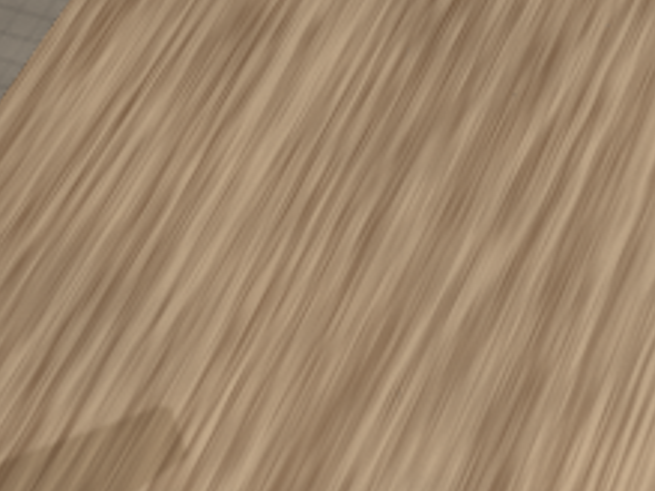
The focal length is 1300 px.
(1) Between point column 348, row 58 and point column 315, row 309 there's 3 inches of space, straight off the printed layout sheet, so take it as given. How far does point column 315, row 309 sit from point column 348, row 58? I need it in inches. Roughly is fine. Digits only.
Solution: 3
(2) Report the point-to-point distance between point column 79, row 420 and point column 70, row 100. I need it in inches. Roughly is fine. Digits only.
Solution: 4
